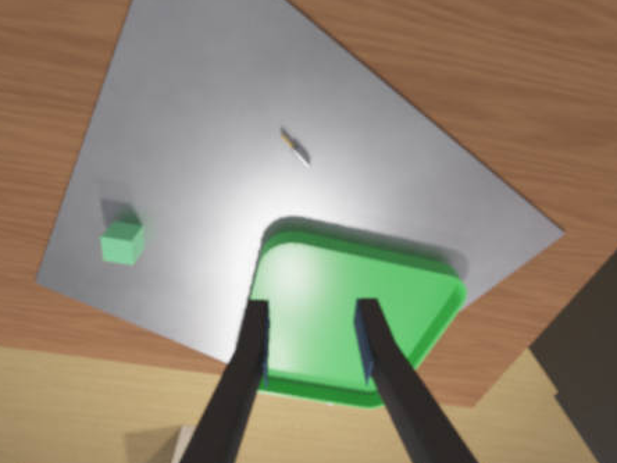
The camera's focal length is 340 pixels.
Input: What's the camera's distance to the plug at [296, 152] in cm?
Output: 33.1
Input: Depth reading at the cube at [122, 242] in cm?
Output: 35.2
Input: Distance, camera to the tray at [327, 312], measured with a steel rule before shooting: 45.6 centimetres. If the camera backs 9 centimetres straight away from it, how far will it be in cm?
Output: 54.6
